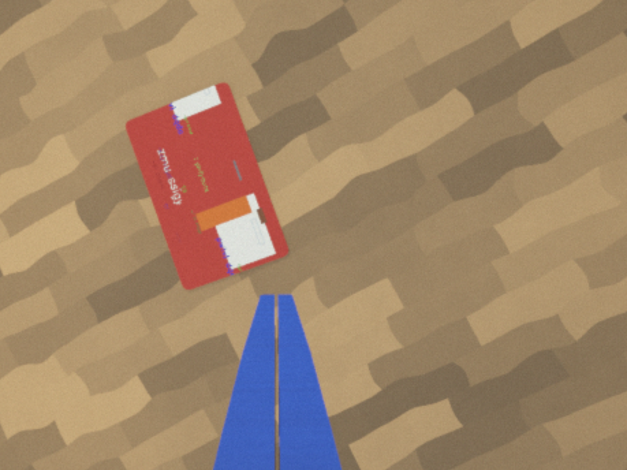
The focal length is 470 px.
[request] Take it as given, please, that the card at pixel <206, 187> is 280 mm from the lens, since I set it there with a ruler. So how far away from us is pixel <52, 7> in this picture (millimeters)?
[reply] 276
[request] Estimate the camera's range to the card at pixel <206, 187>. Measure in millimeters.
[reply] 280
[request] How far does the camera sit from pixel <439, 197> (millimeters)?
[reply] 275
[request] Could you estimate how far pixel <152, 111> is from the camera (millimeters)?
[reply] 278
